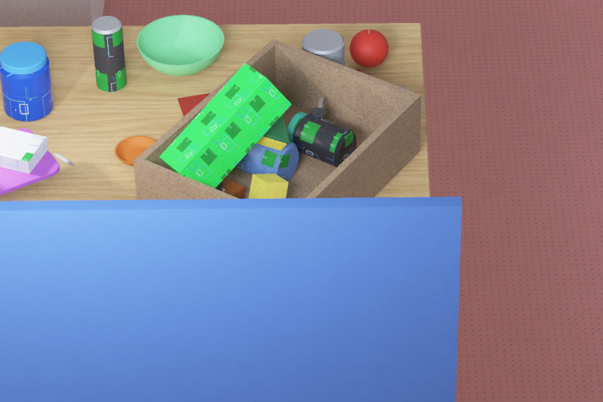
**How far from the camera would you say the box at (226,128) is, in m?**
3.79 metres

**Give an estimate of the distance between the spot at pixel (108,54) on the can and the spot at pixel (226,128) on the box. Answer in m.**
0.41 metres

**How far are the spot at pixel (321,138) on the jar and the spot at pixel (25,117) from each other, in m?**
0.53 metres

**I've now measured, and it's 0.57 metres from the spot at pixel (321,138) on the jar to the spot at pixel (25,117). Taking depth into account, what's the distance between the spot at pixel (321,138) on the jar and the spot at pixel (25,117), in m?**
0.57 metres

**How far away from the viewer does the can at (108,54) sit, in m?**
4.4 metres

